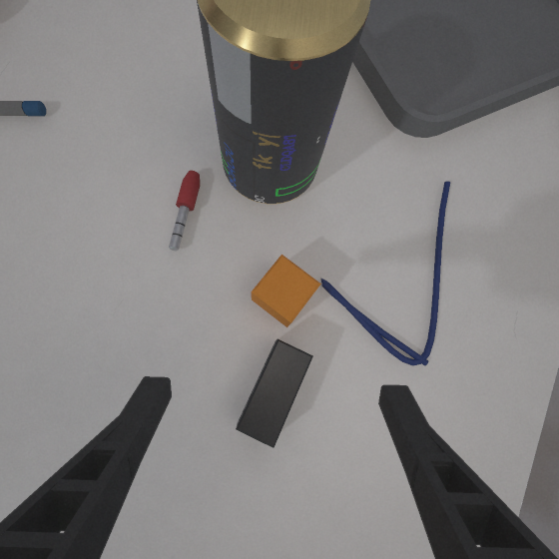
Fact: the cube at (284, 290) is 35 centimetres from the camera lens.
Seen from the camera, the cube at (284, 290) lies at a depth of 35 centimetres.
